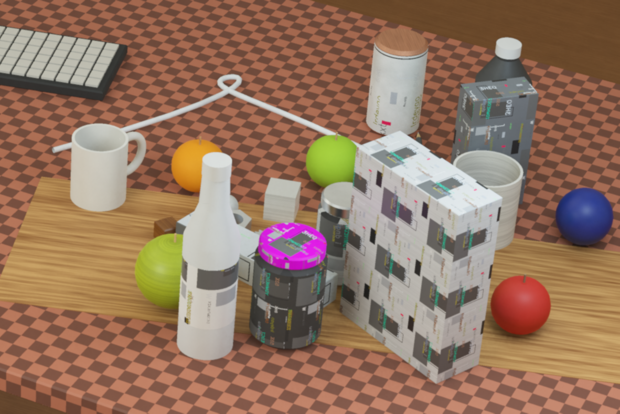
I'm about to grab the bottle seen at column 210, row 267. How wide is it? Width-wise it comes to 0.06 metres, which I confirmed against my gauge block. 0.06 metres
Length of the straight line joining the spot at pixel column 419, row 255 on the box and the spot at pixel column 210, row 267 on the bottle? approximately 0.22 metres
